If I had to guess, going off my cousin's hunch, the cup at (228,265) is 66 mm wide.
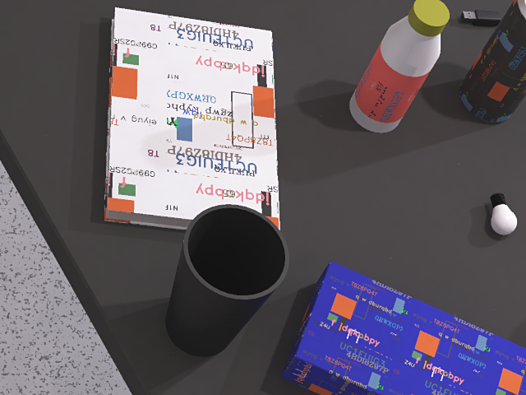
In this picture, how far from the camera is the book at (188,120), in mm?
1120
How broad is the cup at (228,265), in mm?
71
